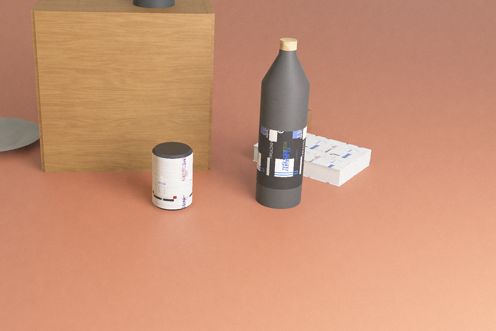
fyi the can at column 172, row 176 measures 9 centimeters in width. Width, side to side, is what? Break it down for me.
True size ≈ 9.0 cm, as given
Answer: 9.0 cm
